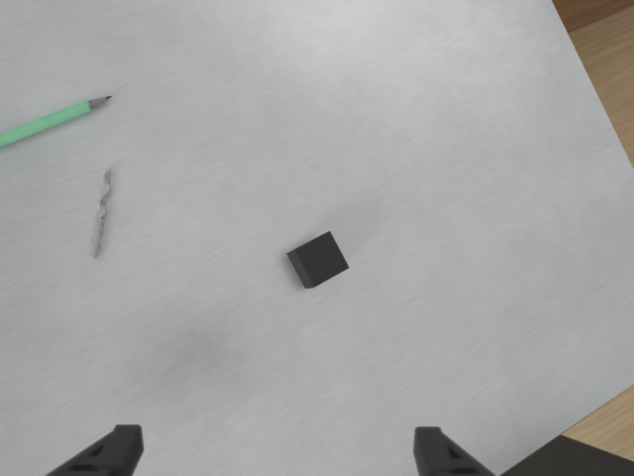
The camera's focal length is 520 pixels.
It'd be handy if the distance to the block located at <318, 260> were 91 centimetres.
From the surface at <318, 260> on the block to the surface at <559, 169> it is 23.7 centimetres.
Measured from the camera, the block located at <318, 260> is 35.7 centimetres away.
